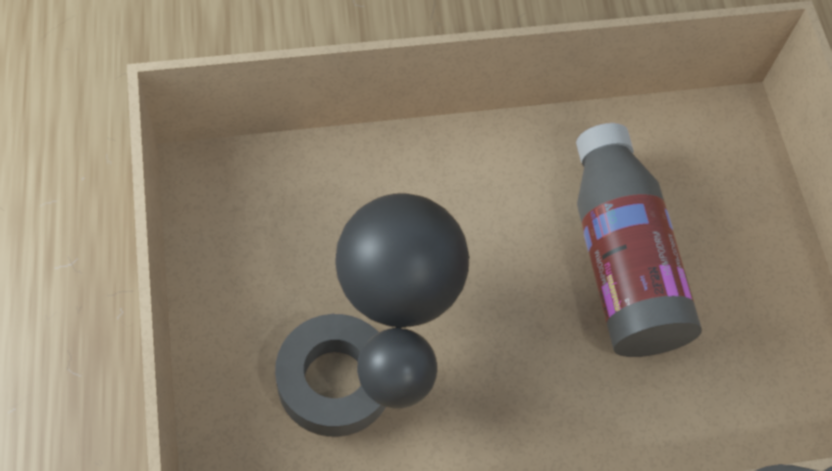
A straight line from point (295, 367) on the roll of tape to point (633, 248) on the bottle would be 19 cm long.
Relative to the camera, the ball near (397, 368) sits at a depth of 53 cm.
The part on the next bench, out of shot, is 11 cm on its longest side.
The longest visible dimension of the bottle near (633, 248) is 13 cm.
